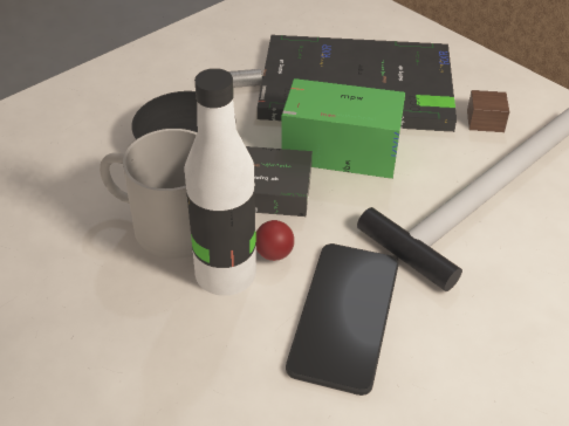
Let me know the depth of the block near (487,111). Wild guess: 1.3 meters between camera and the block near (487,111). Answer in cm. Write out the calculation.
Actual size ≈ 4.6 cm
Opposite edges: (467, 109), (508, 112)
Apparent size = √((508 - 467)² + (112 - 109)²) = 41 px
Focal length ≈ 790 px
Depth = focal length · actual size / apparent size = 790 · 4.6 / 41 = 88.6 cm
